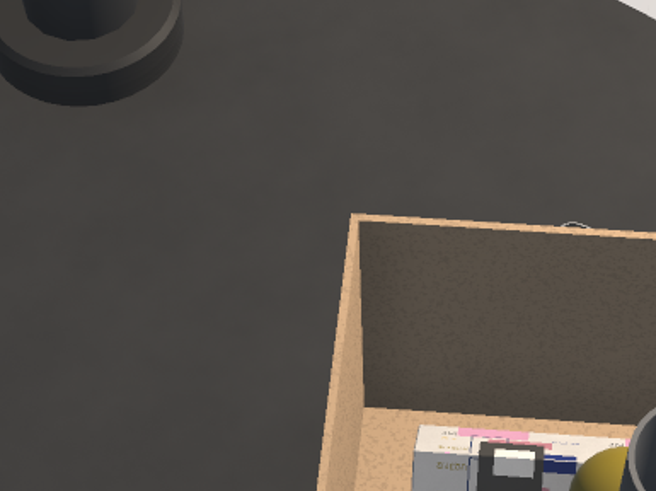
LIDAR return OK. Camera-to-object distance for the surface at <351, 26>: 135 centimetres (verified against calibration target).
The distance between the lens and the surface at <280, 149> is 130 centimetres.
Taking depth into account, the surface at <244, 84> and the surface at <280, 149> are 5 centimetres apart.
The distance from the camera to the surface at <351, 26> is 135 centimetres.
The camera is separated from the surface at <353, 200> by 128 centimetres.
